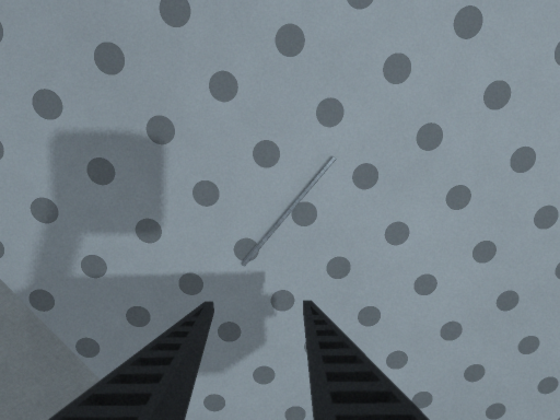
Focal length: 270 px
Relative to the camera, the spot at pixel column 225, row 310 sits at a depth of 164 mm.
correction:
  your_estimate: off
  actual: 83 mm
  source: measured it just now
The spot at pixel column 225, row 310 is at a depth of 83 mm.
